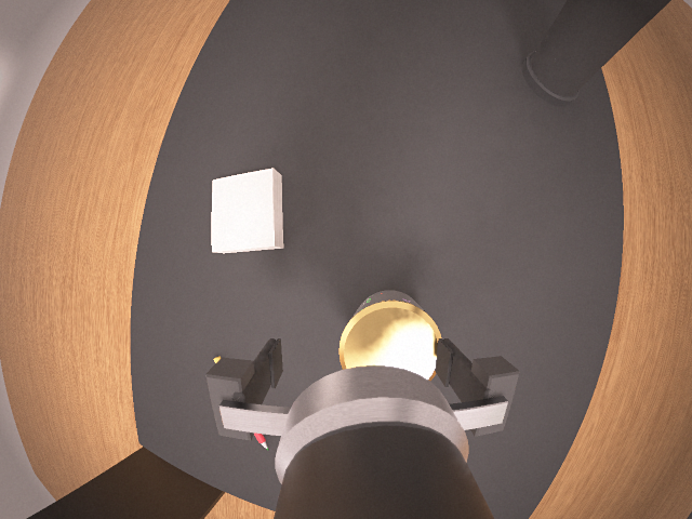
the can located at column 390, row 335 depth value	186 millimeters
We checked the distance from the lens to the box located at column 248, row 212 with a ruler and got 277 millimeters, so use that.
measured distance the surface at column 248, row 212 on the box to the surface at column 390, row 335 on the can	191 millimeters
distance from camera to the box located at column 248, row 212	277 millimeters
